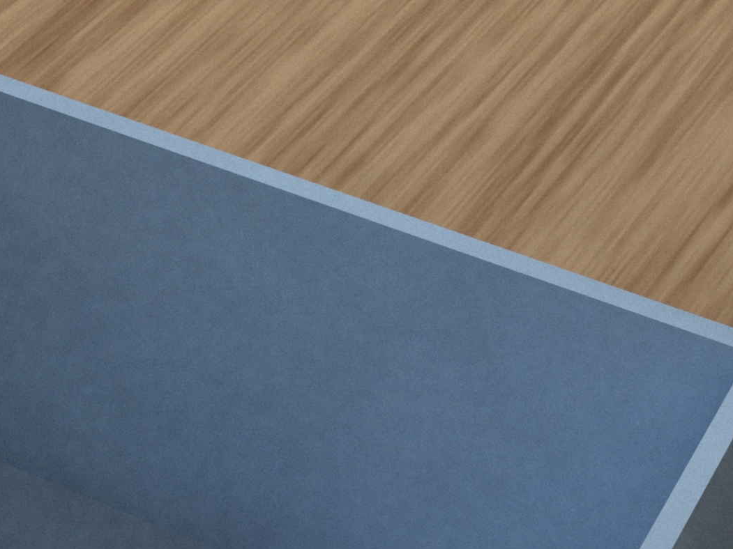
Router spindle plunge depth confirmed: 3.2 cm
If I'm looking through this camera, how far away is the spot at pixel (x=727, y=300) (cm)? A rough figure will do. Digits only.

63

